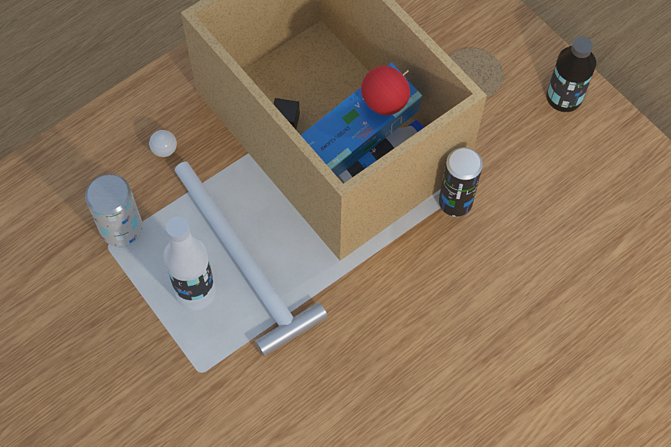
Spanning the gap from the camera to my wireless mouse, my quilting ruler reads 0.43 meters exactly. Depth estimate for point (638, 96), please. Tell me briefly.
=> Looks like 2.62 meters.
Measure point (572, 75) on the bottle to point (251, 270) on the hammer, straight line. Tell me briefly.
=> Around 0.58 meters, point to point.
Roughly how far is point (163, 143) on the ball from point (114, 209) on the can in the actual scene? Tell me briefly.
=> They're about 0.18 meters apart.
